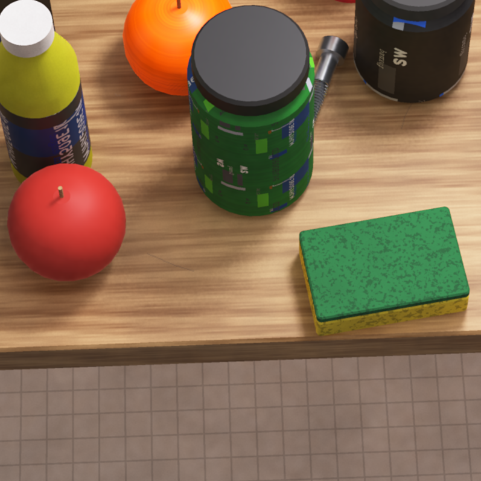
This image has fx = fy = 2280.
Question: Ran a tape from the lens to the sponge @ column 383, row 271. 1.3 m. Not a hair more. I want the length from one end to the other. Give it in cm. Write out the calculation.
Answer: Depth = 130.0 cm (your figure)
Endpoints: (306, 284), (461, 257)
Size in the image = √((461 − 306)² + (284 − 257)²) = 157 px
Physical size = depth × size in the image ÷ focal length = 130.0 × 157 ÷ 2280 = 9.0 cm
